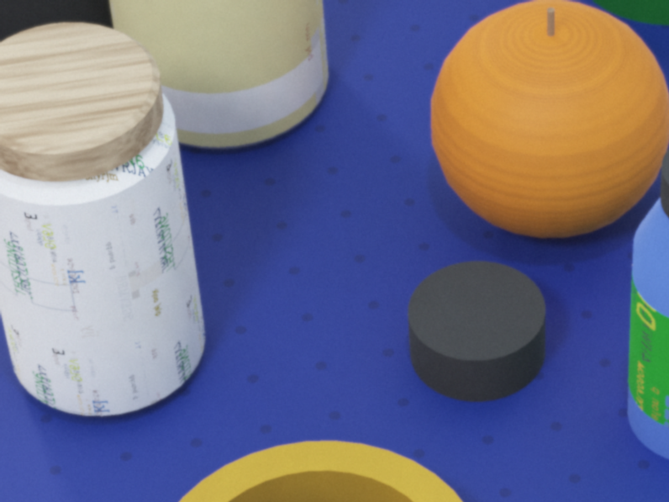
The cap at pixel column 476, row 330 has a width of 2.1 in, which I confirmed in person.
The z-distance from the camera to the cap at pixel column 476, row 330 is 40.1 in.
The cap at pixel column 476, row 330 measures 2.1 in across.
